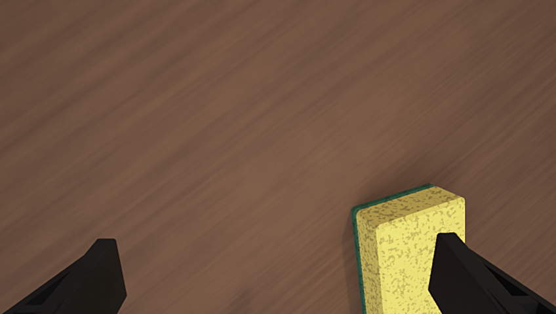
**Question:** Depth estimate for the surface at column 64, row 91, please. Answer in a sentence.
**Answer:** It's about 16.9cm away.

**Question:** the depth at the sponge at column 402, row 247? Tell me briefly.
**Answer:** Looks like 21.6cm.

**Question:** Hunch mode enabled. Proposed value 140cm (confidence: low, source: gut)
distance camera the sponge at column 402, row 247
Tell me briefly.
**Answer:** 21.6cm or so.

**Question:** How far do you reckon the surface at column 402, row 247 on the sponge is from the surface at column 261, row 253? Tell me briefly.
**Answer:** roughly 8.7cm

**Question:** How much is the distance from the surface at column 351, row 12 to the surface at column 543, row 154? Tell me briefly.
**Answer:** roughly 20.5cm

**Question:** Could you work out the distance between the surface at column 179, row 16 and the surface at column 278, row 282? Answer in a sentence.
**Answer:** It comes to 17.2cm.

